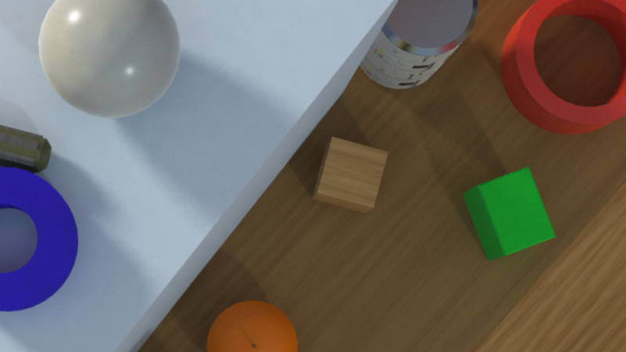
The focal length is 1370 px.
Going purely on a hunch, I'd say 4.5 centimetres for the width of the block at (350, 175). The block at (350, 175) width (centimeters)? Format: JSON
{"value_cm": 4.2}

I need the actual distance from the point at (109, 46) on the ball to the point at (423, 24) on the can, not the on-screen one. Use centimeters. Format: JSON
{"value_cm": 32.9}

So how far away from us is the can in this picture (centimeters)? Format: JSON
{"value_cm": 86.9}

